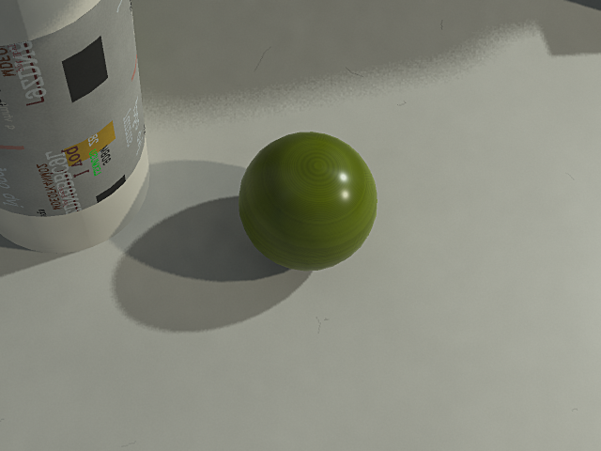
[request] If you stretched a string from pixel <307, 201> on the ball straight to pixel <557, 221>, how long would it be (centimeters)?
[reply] 16.3
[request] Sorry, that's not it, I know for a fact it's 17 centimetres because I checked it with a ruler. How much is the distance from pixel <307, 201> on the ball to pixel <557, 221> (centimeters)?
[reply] 17
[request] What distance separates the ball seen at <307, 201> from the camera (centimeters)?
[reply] 33.4
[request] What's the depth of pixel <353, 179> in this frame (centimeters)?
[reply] 34.3
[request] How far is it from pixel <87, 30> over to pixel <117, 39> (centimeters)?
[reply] 2.4
